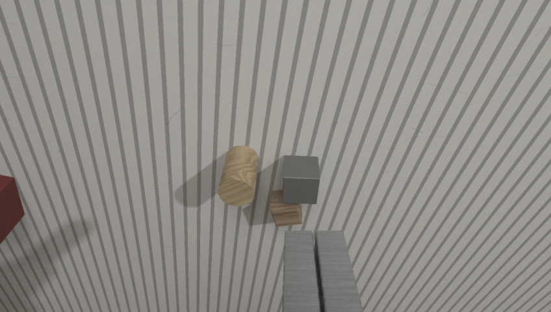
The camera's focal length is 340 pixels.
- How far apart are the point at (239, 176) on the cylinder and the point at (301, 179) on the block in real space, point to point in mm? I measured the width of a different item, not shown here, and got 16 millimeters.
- 48 millimeters
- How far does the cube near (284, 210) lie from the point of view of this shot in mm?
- 291 millimeters
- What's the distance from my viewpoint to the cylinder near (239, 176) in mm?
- 250 millimeters
